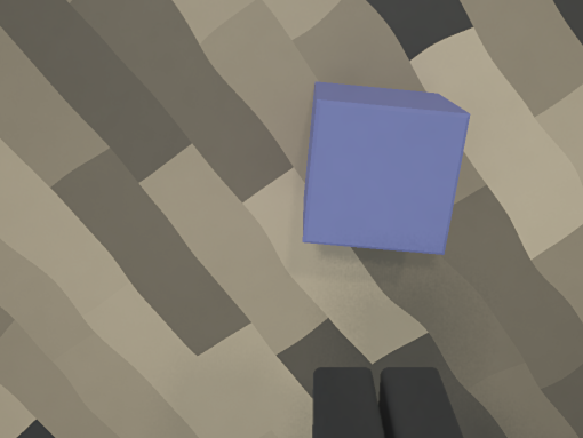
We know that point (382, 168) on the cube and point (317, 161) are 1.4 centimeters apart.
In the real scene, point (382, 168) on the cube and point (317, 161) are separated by 1.4 centimeters, point to point.
